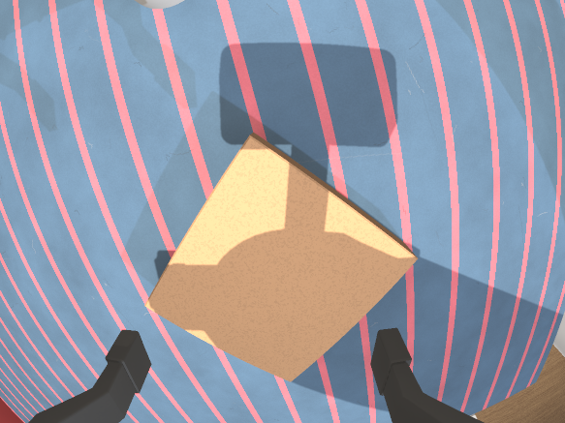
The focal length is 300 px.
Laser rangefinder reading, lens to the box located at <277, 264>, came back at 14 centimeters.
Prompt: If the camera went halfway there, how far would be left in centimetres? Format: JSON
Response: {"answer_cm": 7}

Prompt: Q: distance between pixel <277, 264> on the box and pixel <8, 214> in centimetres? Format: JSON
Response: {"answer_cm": 19.5}

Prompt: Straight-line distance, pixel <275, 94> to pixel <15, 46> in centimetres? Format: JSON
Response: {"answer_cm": 17.3}

